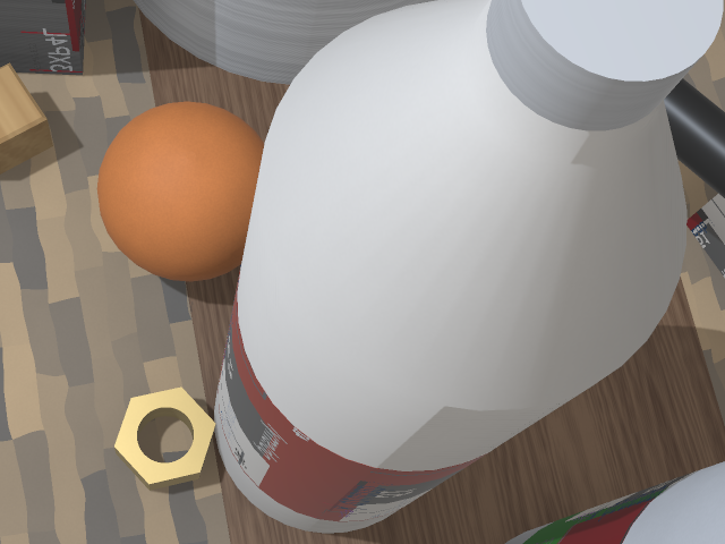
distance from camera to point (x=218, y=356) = 17.9 inches
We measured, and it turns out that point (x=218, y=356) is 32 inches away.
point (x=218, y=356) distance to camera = 32 inches
